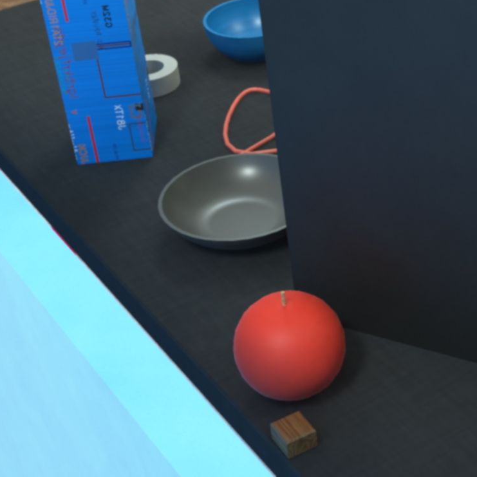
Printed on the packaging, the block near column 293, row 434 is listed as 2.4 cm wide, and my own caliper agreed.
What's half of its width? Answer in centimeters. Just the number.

1.2

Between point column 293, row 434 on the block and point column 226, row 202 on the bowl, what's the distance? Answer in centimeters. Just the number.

29.8

